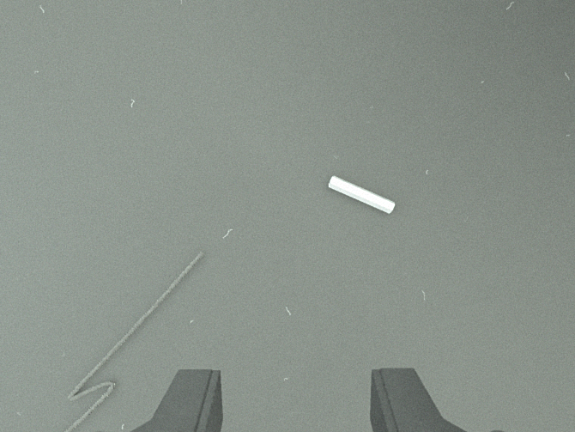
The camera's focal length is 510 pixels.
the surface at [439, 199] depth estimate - 398 mm
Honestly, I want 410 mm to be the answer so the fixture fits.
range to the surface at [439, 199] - 398 mm
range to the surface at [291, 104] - 395 mm
